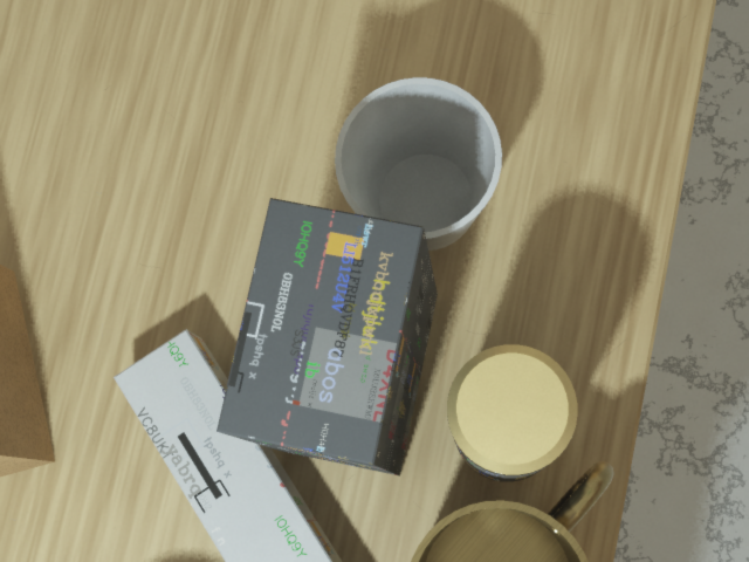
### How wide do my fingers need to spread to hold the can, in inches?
2.1

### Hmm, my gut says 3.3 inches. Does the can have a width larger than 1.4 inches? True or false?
True.

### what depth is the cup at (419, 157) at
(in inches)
26.1

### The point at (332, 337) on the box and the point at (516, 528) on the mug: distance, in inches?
7.4

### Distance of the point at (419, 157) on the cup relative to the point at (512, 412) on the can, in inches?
7.8

